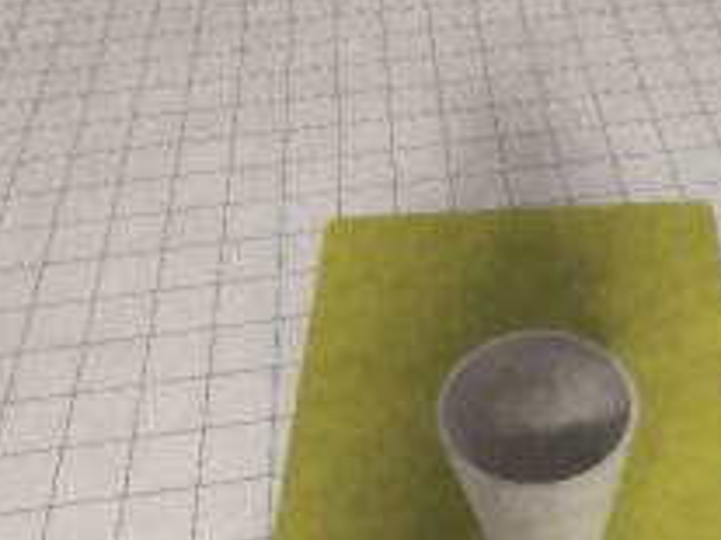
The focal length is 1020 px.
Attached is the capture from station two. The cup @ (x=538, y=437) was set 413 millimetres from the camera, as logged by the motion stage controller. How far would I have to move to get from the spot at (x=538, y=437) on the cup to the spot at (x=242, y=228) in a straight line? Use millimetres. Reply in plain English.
As the crow flies, the spot at (x=538, y=437) on the cup to the spot at (x=242, y=228) is 230 millimetres.
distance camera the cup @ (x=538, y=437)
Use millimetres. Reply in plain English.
The cup @ (x=538, y=437) is at a depth of 413 millimetres.
